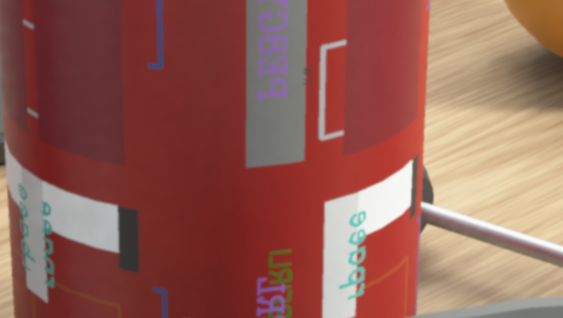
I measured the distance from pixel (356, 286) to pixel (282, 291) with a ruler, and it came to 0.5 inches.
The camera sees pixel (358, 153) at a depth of 10.6 inches.
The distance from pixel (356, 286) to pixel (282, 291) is 0.5 inches.
